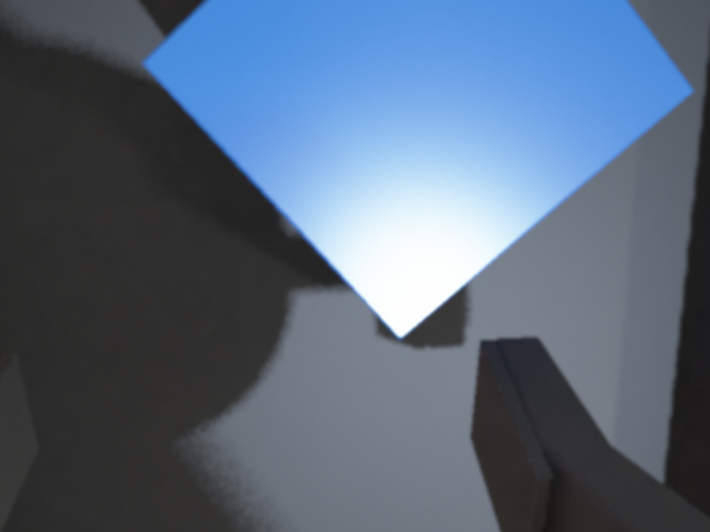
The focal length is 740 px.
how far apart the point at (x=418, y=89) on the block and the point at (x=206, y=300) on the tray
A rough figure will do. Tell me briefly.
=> About 3 inches.
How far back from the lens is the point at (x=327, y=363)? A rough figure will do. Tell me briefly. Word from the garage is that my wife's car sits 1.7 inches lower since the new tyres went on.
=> Roughly 6 inches.
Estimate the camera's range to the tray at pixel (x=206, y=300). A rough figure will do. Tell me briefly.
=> Maybe 6 inches.
